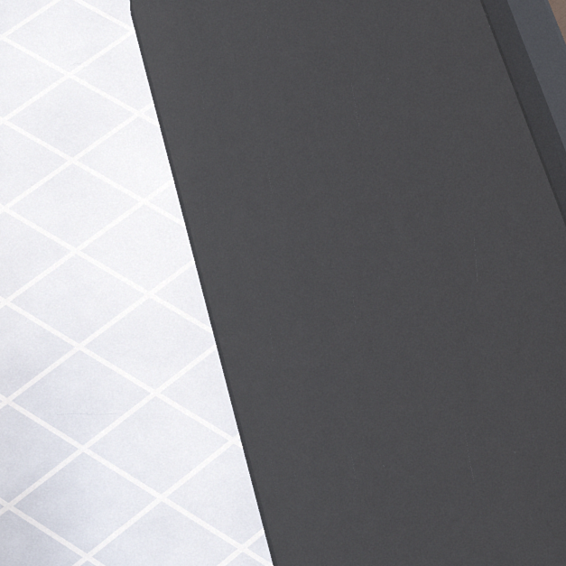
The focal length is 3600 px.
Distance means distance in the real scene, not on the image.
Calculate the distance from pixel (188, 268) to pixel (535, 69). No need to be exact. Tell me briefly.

~73 cm

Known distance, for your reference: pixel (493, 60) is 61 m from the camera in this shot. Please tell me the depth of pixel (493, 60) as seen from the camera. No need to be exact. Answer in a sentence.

I think there's been a mix-up: it looks like 61 cm, not 61 m.

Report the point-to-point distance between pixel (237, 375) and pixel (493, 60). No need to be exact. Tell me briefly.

Somewhere around 43 cm.

